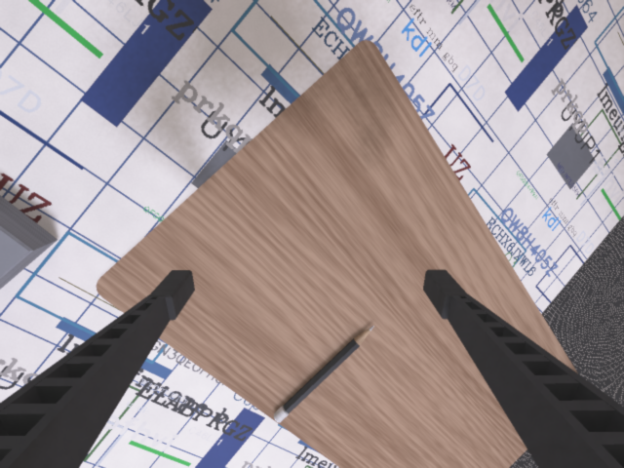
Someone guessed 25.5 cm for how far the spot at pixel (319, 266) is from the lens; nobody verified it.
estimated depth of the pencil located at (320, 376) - 22.9 cm.
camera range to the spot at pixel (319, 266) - 21.5 cm.
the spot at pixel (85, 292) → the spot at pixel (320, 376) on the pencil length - 17 cm.
